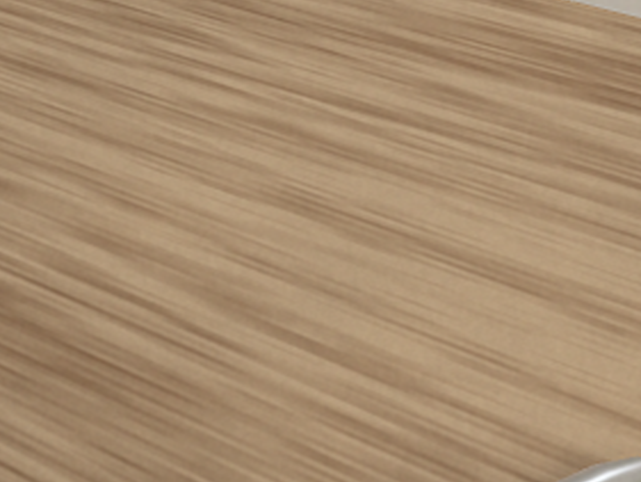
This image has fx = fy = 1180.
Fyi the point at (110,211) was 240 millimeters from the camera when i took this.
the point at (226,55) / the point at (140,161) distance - 37 millimeters
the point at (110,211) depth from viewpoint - 240 millimeters
